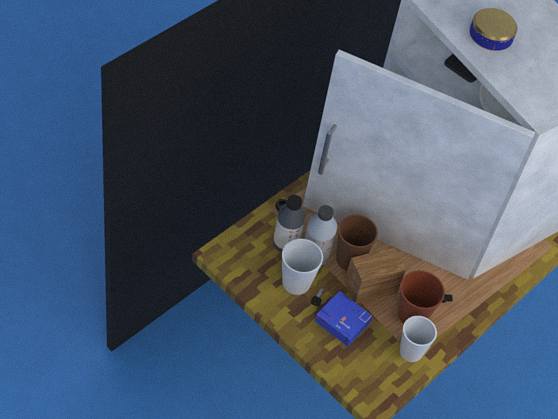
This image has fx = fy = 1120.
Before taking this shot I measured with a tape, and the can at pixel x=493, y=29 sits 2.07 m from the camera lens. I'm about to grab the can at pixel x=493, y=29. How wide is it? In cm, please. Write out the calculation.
Depth ≈ 207.0 cm (as stated)
Endpoints: (472, 21), (514, 37)
Apparent span = √((514 − 472)² + (37 − 21)²) = 45 px
Physical span = depth × apparent span ÷ focal length = 207.0 × 45 ÷ 1120 = 8.3 cm
